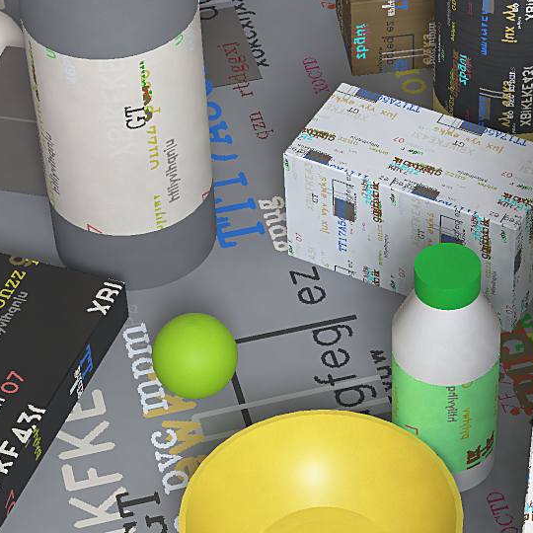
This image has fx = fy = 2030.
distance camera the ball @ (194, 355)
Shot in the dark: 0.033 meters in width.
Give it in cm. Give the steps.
Real size ≈ 4.1 cm
Edge pixels: (164, 386), (224, 326)
Apparent size = sqrt((224 - 164)^2 + (386 - 326)^2) = 85 px
Depth = focal length * real size / apparent size = 2030 * 4.1 / 85 = 97.9 cm
